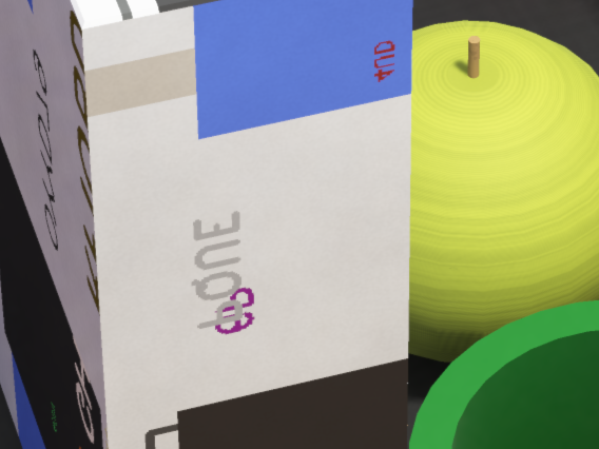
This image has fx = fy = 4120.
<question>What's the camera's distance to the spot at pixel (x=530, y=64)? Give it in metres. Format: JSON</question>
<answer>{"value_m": 0.892}</answer>
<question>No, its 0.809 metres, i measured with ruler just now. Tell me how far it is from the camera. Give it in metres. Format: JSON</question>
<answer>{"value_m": 0.809}</answer>
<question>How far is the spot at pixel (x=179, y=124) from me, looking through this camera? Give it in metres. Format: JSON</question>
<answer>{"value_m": 0.661}</answer>
